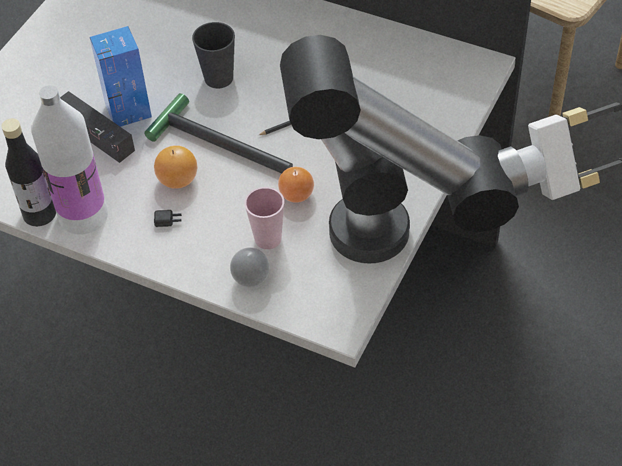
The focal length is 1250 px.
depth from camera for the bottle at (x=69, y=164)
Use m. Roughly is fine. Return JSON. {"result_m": 2.1}
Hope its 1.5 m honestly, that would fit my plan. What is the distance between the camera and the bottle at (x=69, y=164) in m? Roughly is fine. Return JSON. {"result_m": 2.1}
